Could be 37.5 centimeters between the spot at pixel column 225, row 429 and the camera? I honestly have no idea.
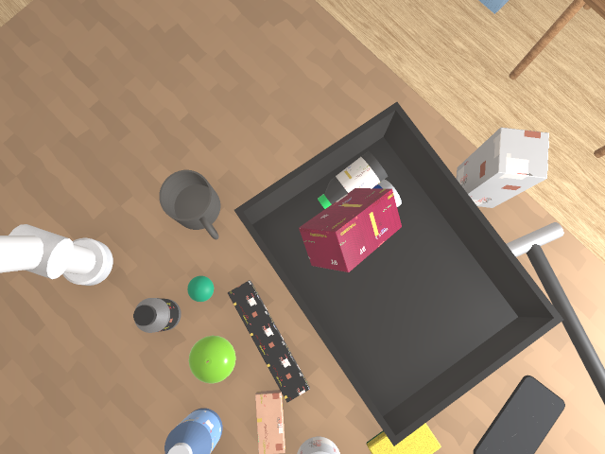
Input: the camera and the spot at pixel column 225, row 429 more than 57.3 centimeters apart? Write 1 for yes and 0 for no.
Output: 1
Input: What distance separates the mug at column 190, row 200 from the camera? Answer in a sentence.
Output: The depth of the mug at column 190, row 200 is 84.1 centimeters.
